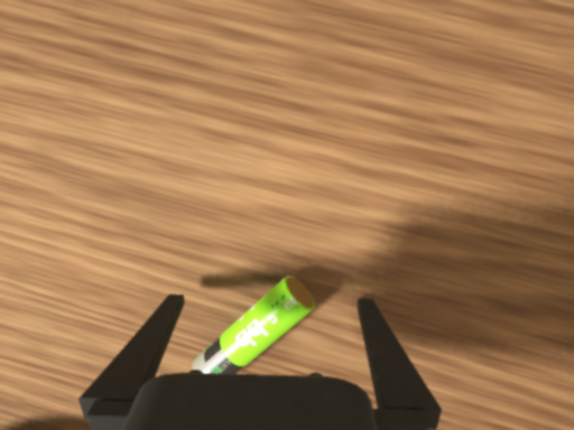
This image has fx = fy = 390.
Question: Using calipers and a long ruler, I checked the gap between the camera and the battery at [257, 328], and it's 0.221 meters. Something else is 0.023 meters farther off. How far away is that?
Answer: That comes to 0.244 meters.

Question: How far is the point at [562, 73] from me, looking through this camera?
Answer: That's 0.185 meters.

